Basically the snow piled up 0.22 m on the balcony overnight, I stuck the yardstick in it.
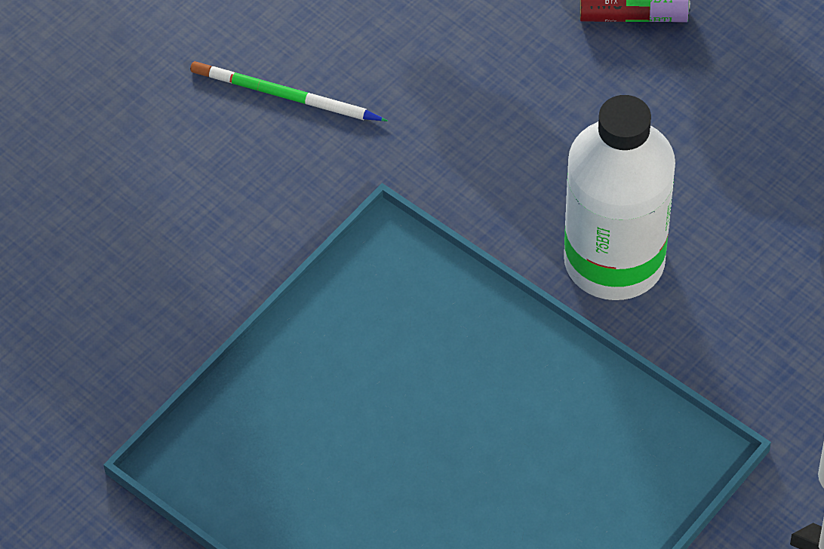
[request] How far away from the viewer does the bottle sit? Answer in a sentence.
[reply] It's roughly 1.65 m from the lens.
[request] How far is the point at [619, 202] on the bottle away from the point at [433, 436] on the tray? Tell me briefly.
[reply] Just about 0.18 m.
